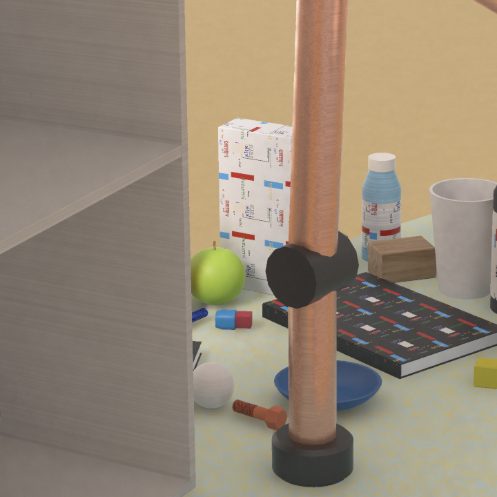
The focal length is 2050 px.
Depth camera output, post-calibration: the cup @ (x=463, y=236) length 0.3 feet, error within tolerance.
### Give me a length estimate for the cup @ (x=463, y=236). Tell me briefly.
It's 0.3 feet.

